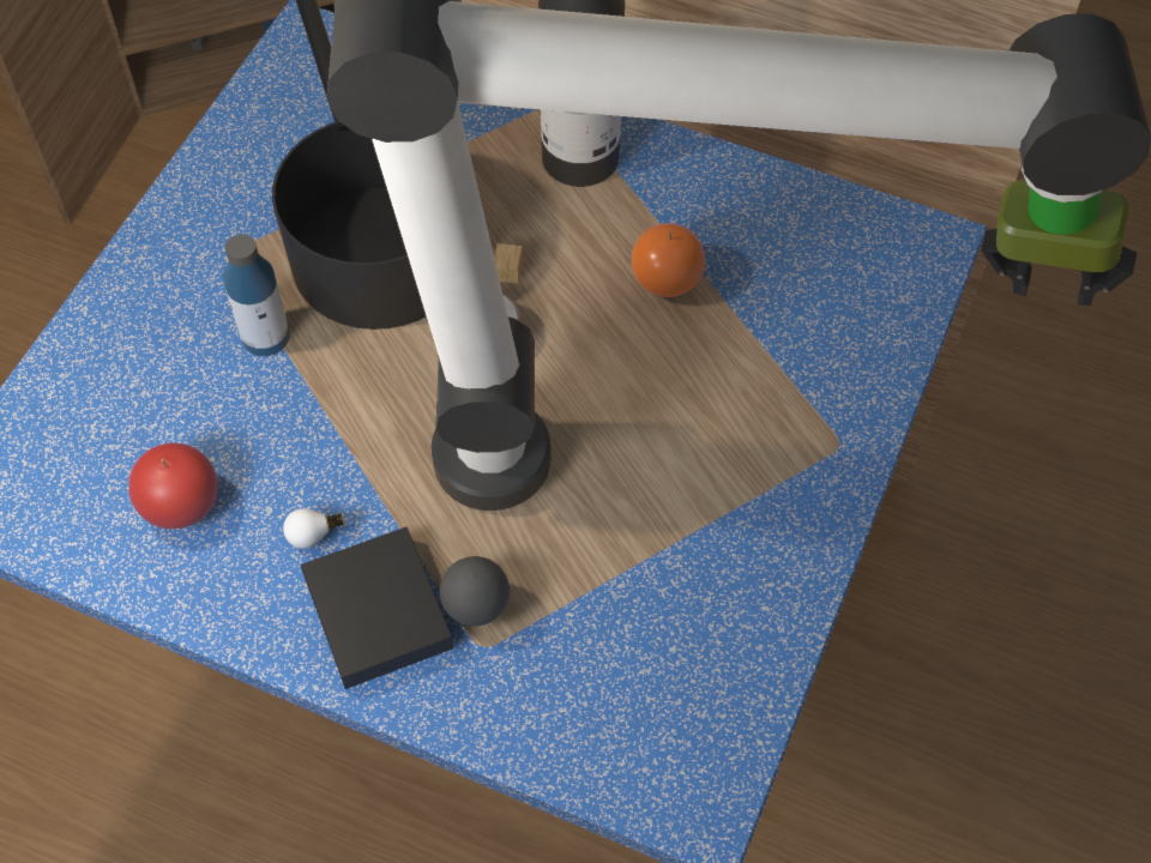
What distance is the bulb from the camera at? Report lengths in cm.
154 cm

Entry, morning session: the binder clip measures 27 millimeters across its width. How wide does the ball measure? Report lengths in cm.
6 cm

